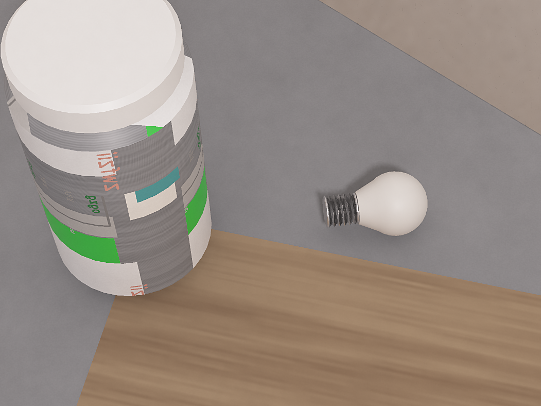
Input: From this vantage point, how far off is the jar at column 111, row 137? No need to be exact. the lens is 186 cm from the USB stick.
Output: The depth of the jar at column 111, row 137 is 39 cm.
